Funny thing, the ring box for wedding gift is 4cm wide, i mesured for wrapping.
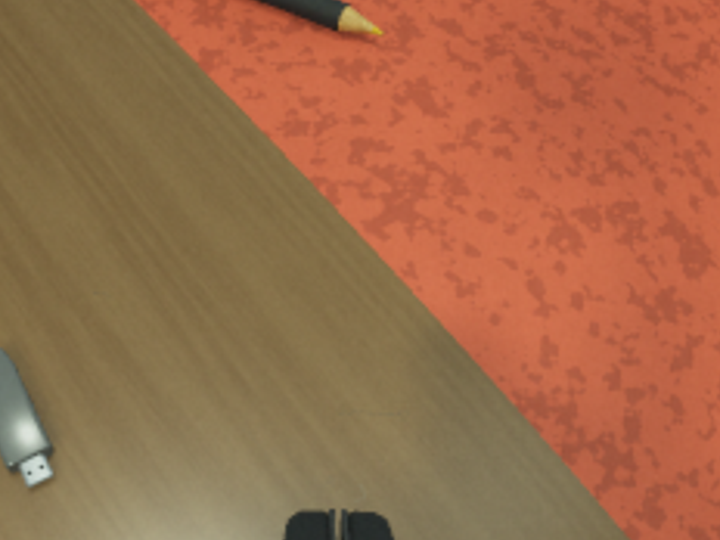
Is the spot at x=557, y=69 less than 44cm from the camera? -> Yes
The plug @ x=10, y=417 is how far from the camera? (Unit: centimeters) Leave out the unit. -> 22
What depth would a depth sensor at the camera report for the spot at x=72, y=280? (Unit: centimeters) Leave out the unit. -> 25
